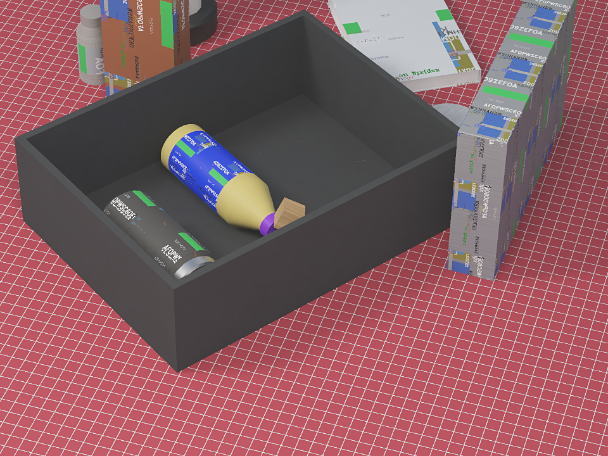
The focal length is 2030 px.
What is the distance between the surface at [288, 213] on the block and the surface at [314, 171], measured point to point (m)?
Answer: 0.17 m
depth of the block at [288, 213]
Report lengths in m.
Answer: 2.19 m
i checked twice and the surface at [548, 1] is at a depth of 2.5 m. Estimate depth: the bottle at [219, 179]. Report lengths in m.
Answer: 2.47 m
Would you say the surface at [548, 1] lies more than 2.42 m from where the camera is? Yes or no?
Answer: yes
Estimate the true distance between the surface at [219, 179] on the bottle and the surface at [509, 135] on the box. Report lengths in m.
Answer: 0.38 m
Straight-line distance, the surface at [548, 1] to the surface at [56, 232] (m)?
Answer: 0.67 m
